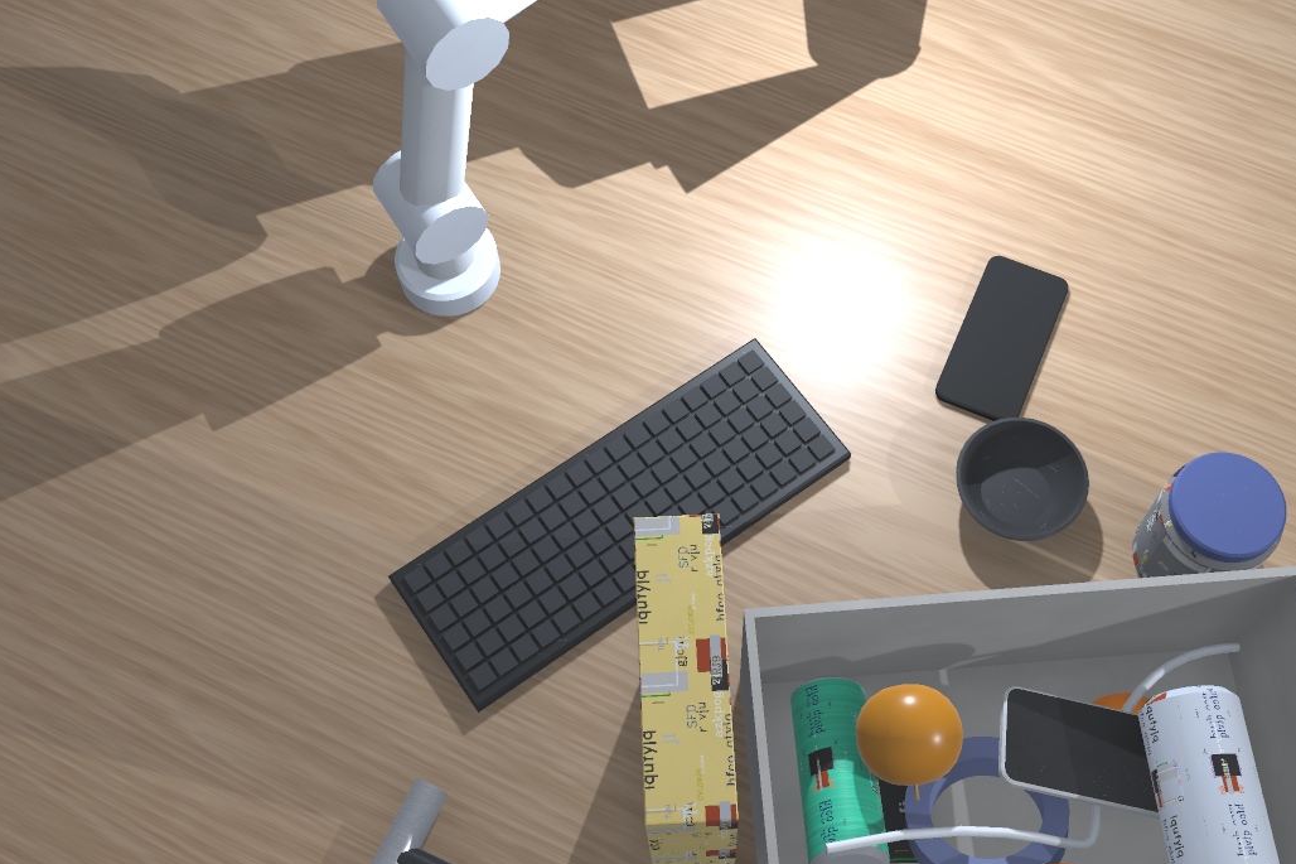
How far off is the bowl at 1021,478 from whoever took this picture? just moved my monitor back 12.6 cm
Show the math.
Actual span ≈ 10.2 cm
Edges: (957, 479), (1088, 479)
Apparent span = 1088 − 957 = 131 px
Focal length ≈ 1620 px
Distance = focal length × actual span / apparent span = 1620 × 10.2 / 131 = 126.1 cm
